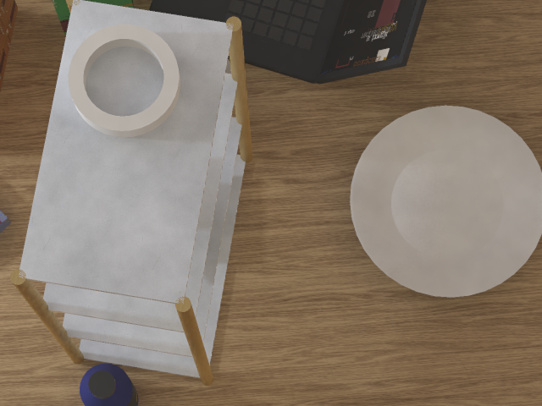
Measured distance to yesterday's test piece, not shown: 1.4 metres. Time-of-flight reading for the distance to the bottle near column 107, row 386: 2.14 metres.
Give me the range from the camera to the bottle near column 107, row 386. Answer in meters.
2.14 metres.
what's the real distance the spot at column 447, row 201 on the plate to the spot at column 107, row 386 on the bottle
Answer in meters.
0.47 metres.
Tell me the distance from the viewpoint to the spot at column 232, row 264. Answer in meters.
2.31 metres.
